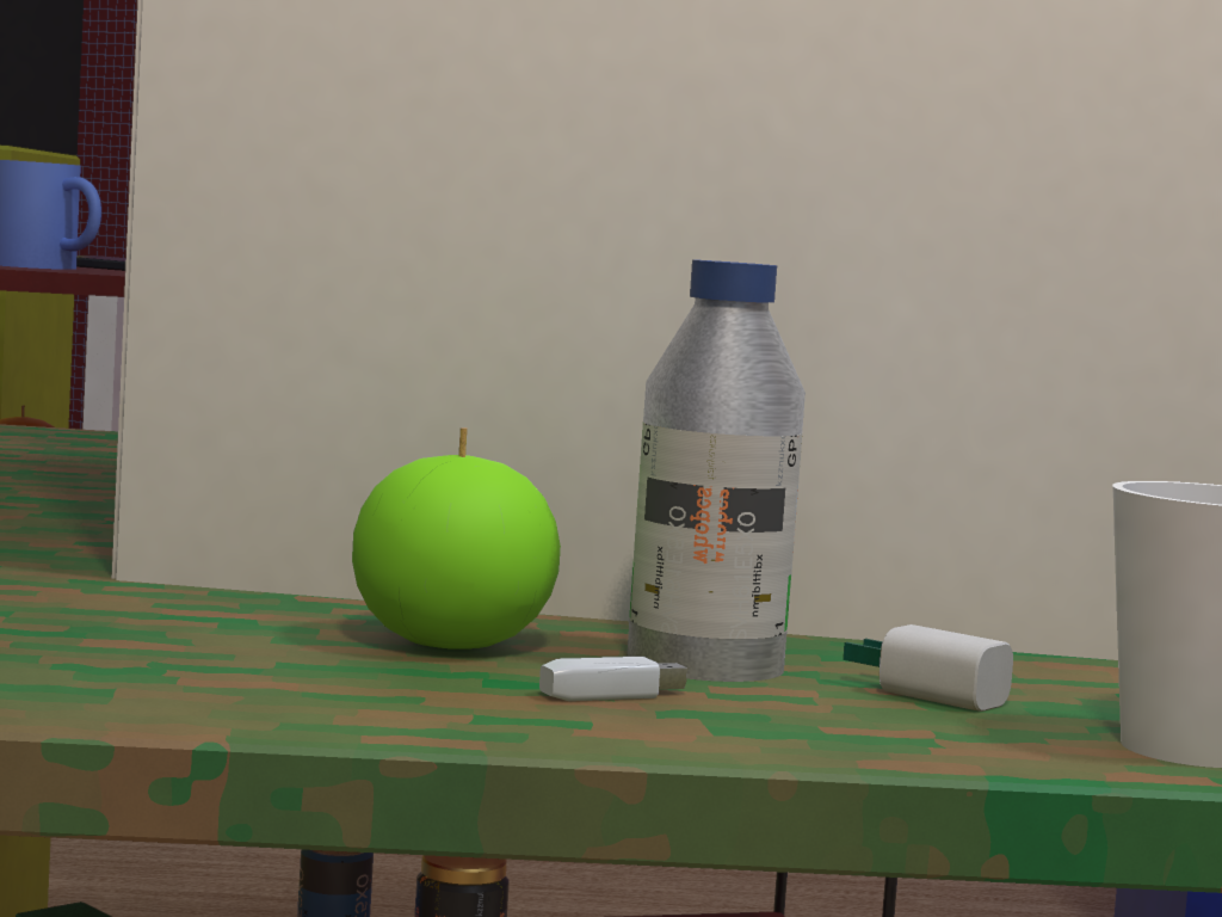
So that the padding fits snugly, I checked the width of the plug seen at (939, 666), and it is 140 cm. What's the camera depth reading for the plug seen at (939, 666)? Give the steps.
140 cm can't be right, so I'll go by the picture.
Real size ≈ 2.3 cm
Edge pixels: (921, 697), (934, 629)
Size in pixels = √((934 - 921)² + (697 - 629)²) = 69 px
Focal length ≈ 2260 px
Distance from the camera = focal length × real size / size in pixels = 2260 × 2.3 / 69 = 75.3 cm
